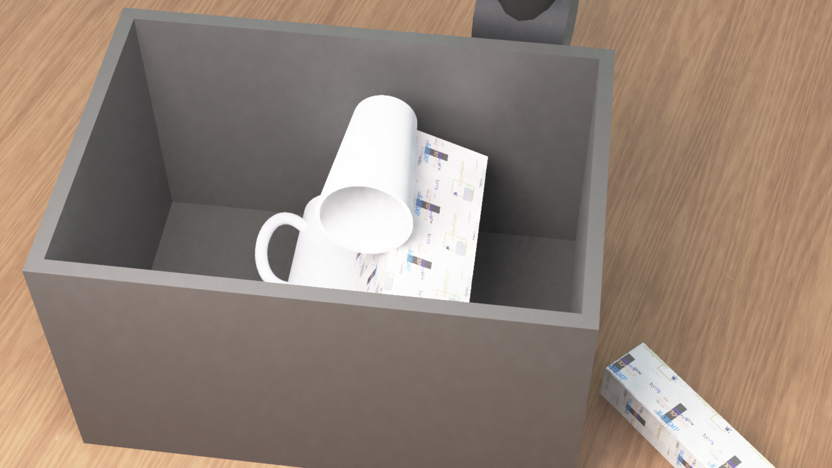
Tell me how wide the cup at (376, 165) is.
6.2 centimeters
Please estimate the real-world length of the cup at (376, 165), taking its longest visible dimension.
12.1 centimeters
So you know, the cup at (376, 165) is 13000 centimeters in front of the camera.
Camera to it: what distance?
I think there's been a mix-up: it looks like 101.7 centimeters, not 13000 centimeters.
